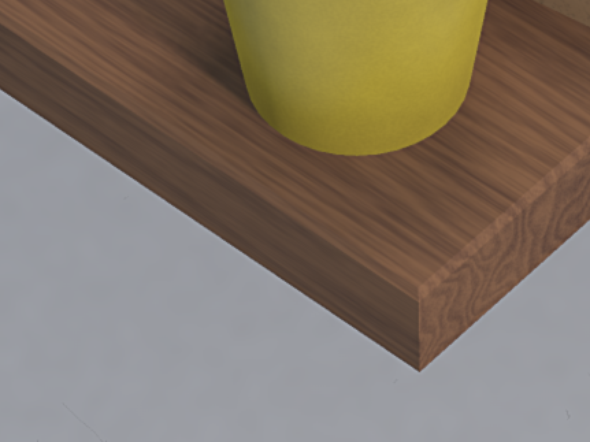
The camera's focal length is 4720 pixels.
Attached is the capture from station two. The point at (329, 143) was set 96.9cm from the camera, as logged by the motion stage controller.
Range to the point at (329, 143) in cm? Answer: 96.9cm.
